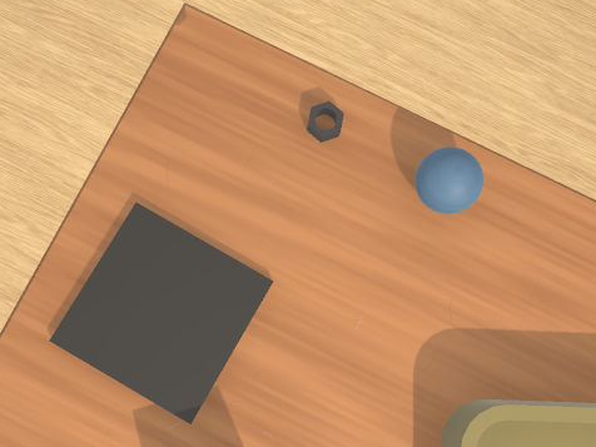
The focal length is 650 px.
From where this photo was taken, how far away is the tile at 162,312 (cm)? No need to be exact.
29 centimeters.
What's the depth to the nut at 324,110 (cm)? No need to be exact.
32 centimeters.
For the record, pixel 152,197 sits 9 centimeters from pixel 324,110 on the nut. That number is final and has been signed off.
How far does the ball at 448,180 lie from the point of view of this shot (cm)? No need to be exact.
28 centimeters.
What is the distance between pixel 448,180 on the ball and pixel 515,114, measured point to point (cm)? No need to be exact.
80 centimeters.
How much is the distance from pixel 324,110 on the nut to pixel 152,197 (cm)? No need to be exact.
9 centimeters.
